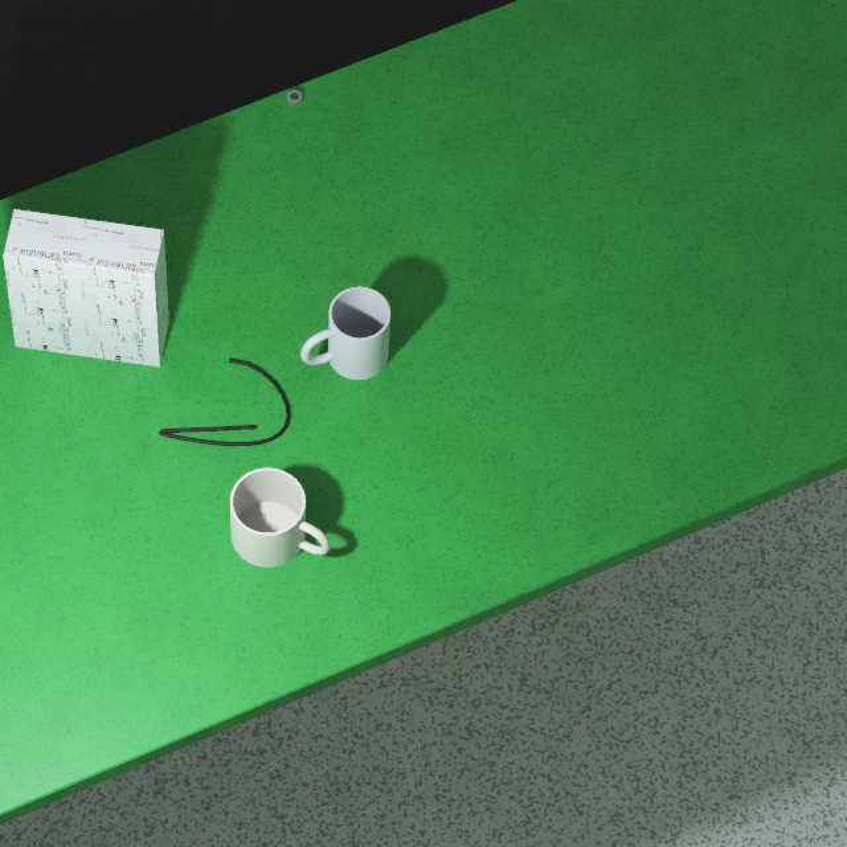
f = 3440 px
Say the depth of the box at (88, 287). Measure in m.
3.69 m.
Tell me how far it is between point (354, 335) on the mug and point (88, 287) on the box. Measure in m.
0.33 m.
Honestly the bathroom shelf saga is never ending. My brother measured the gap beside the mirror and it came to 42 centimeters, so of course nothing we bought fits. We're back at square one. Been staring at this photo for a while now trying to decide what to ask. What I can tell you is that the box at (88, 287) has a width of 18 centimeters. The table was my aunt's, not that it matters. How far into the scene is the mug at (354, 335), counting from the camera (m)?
3.85 m.
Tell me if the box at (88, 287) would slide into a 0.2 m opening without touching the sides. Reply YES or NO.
YES.
